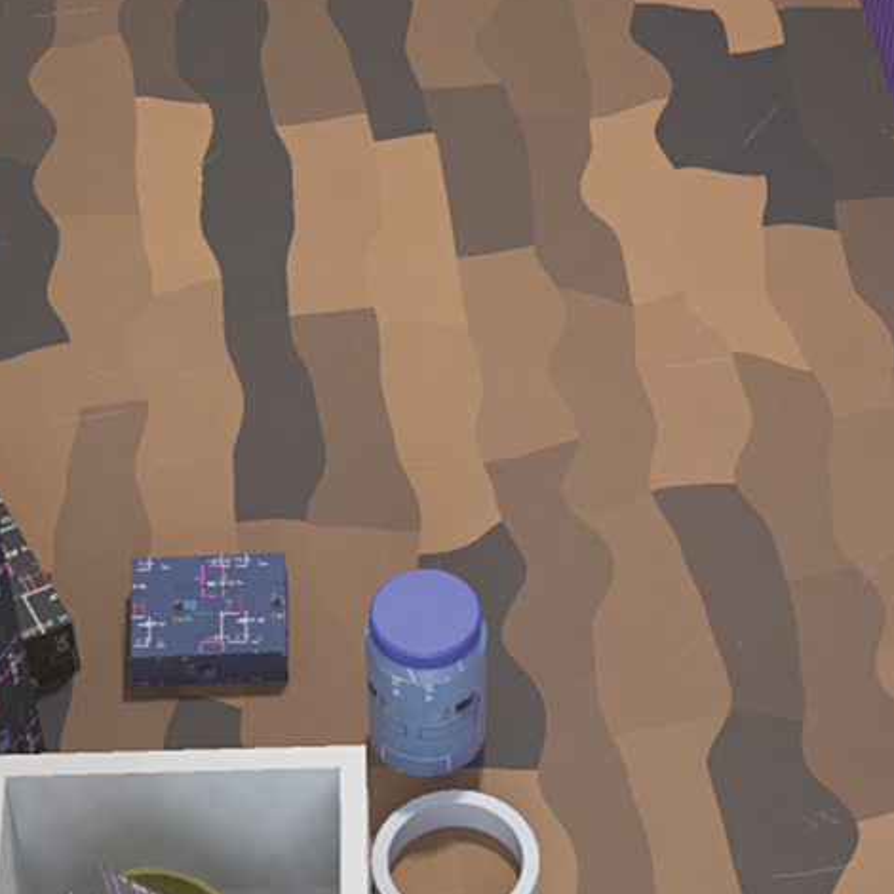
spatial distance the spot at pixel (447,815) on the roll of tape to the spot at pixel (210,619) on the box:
0.19 m
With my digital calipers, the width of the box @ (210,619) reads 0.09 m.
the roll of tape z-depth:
1.53 m
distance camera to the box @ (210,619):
1.59 m
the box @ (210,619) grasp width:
0.09 m
